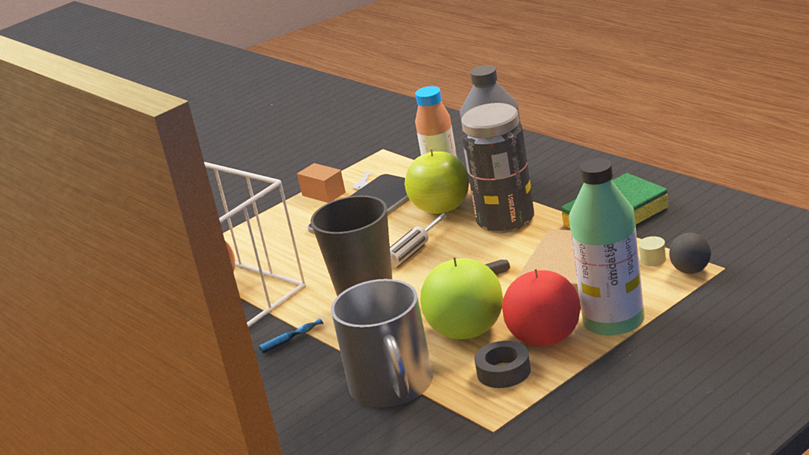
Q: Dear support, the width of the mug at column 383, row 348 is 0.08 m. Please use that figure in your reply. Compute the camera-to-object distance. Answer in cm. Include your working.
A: True size = 8.0 cm (your figure)
Endpoints: (341, 352), (424, 333)
Apparent size = √((424 − 341)² + (352 − 333)²) = 85 px
Focal length ≈ 1380 px
Distance from the camera = focal length × true size / apparent size = 1380 × 8.0 / 85 = 129.9 cm
